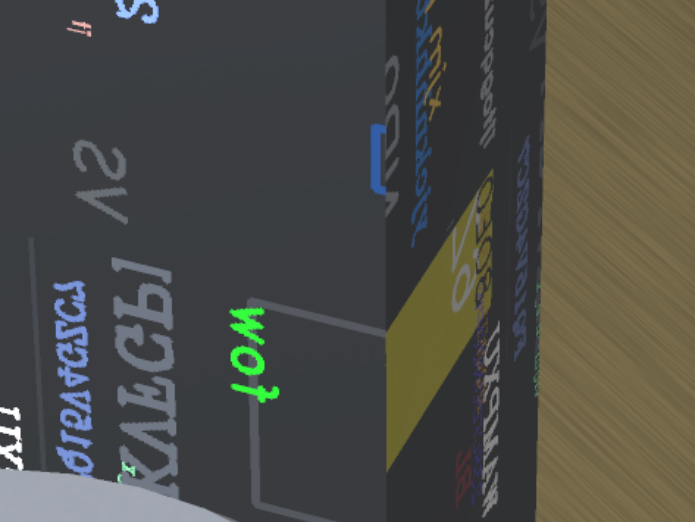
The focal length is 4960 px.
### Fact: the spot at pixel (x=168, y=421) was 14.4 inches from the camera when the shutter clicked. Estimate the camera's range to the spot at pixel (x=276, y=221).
13.8 inches.

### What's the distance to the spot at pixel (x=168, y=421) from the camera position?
14.4 inches.

